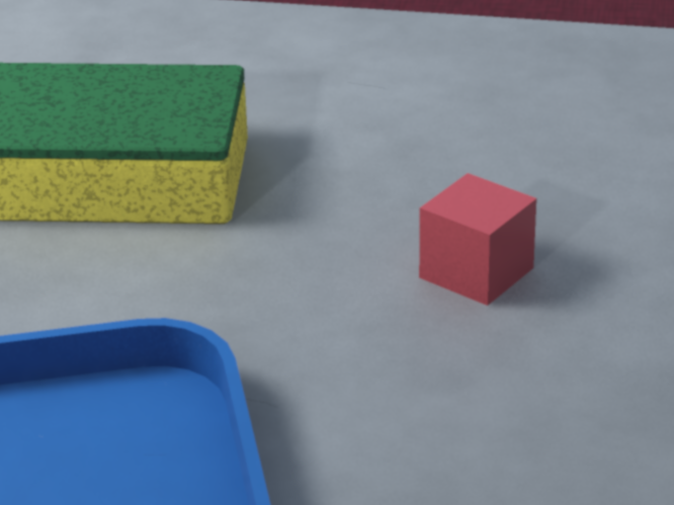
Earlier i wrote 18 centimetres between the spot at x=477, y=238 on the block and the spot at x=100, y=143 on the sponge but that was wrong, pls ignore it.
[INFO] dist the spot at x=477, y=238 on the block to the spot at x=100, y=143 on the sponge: 16 centimetres
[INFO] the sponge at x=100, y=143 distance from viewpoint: 76 centimetres
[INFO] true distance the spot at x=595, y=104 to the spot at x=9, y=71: 26 centimetres
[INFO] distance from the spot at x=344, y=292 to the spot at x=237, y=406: 11 centimetres
